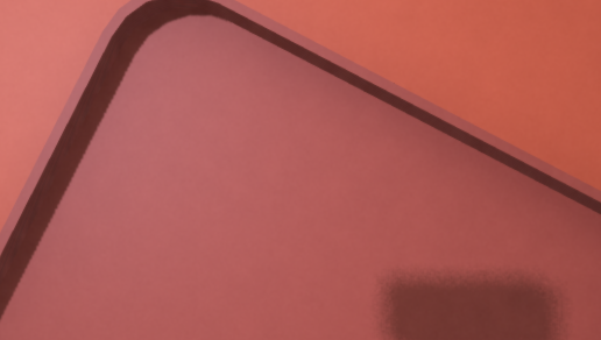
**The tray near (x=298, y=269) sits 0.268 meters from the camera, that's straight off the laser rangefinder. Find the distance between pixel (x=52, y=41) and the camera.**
About 0.257 meters.

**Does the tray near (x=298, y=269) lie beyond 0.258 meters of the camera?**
Yes.

